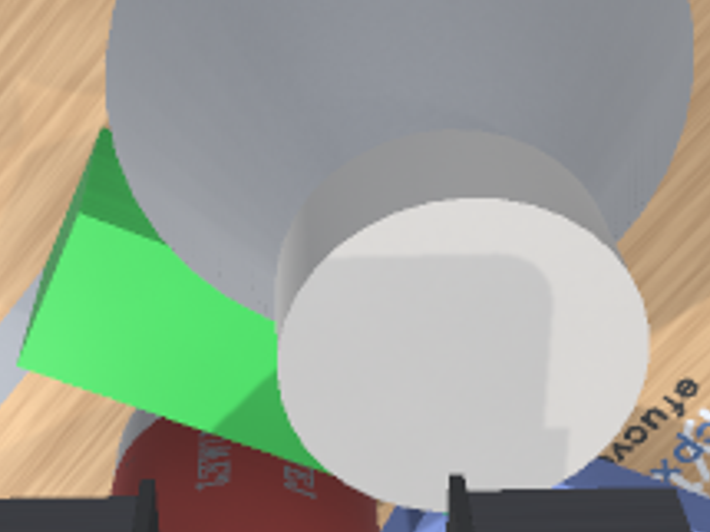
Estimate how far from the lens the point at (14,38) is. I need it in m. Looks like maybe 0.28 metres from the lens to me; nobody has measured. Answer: About 0.294 metres.
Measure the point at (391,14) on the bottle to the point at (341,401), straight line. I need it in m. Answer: I'd say 0.039 metres.
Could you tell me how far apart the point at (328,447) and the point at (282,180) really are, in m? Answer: Close to 0.028 metres.
